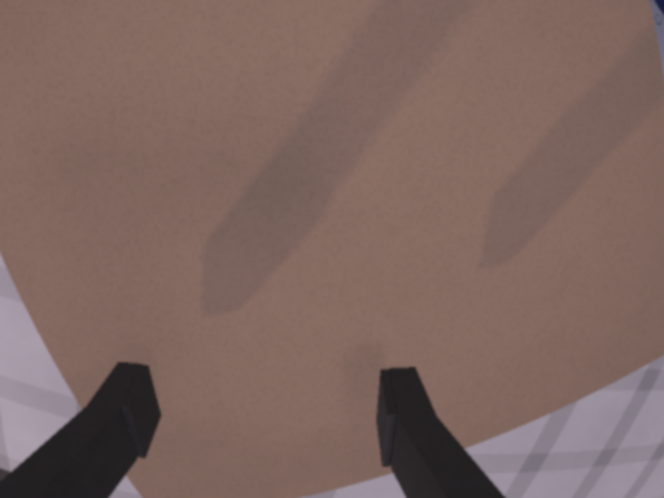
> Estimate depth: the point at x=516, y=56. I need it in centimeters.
approx. 11.9 cm
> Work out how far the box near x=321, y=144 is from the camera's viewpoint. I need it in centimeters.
approx. 12.2 cm
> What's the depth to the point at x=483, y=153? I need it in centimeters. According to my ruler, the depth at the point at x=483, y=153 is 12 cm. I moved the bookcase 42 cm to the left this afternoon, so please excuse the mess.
12 cm
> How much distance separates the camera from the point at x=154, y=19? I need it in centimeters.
approx. 10 cm
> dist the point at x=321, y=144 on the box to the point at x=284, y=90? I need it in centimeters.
approx. 1.6 cm
